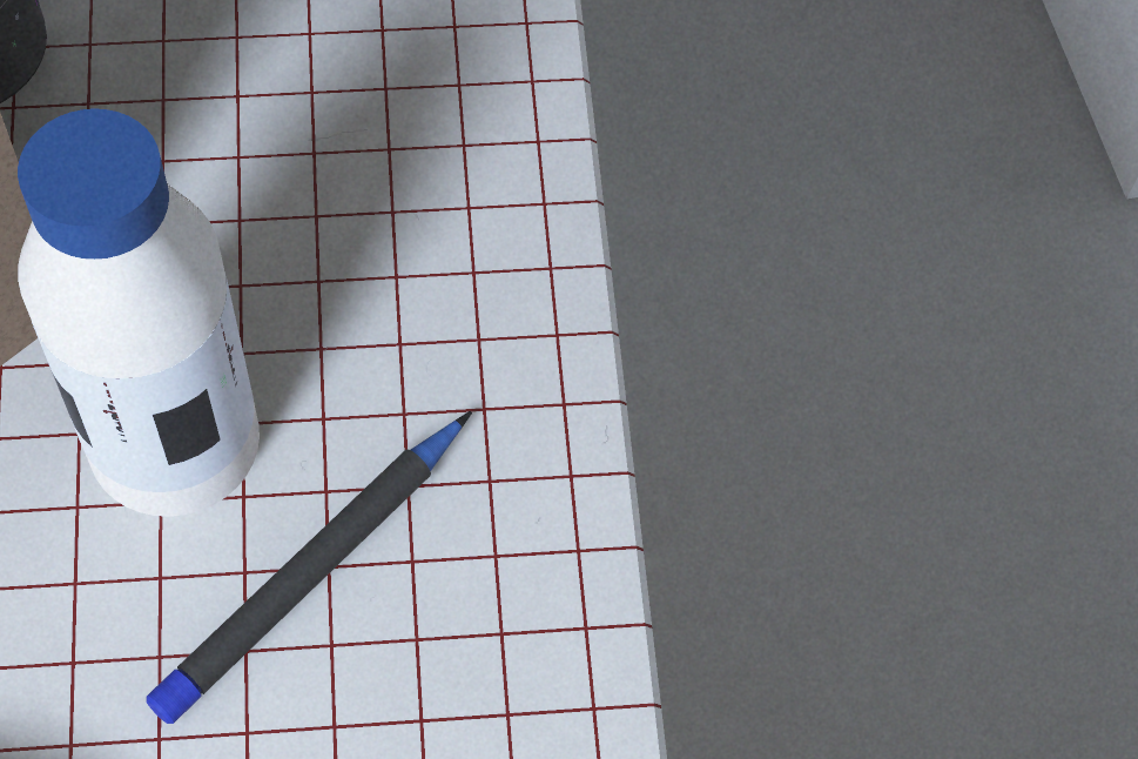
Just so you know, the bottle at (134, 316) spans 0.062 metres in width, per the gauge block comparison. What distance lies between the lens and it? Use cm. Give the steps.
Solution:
Real size ~ 6.2 cm (as stated)
Edge pixels: (42, 346), (225, 276)
Size in the image = sqrt((225 - 42)**2 + (346 - 276)**2) = 196 px
Focal length ~ 1980 px
Distance from the camera = focal length * real size / size in the image = 1980 * 6.2 / 196 = 62.6 cm
